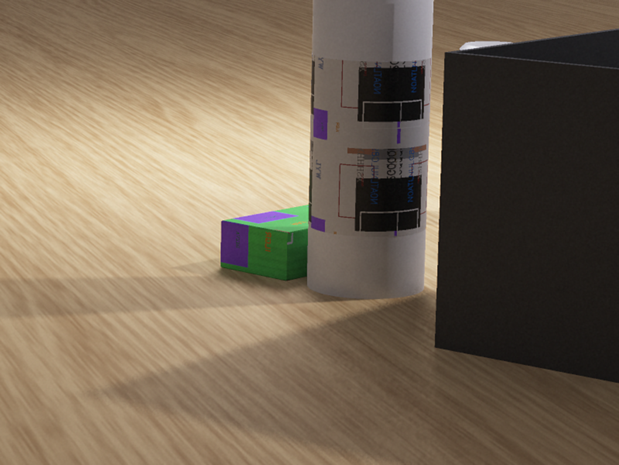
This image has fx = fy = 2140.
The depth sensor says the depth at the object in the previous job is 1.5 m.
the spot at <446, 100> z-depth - 1.204 m.
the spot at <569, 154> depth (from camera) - 1.161 m.
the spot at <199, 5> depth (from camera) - 3.374 m.
